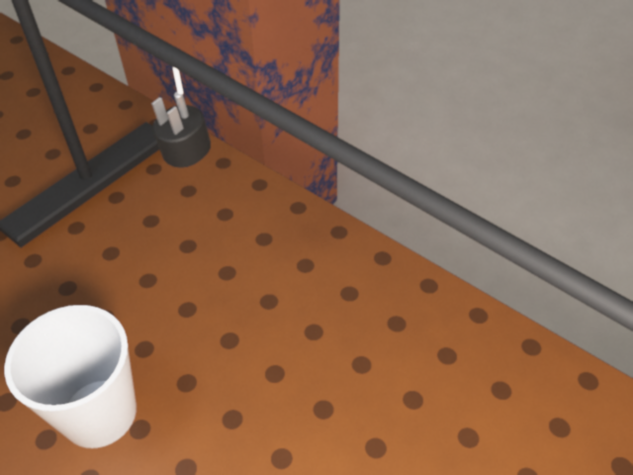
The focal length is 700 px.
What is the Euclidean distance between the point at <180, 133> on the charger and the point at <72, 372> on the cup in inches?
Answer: 7.2 inches.
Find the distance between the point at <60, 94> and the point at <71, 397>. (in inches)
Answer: 8.8 inches.
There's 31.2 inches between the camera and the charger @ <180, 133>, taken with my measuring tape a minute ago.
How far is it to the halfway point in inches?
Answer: 15.6 inches.
